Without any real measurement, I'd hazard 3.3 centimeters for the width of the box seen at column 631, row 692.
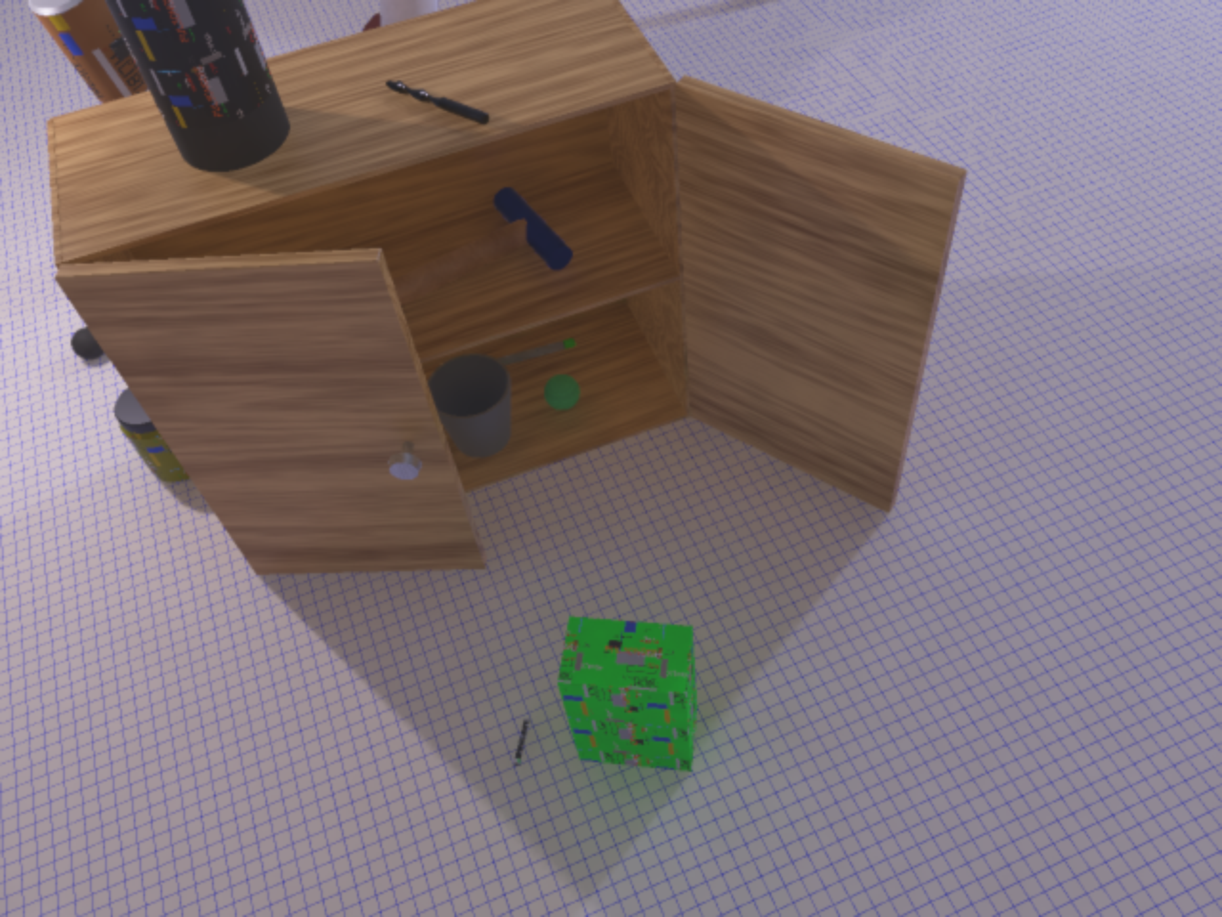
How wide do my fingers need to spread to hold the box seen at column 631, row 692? Roughly 10.8 centimeters
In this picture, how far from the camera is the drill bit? Roughly 84.5 centimeters
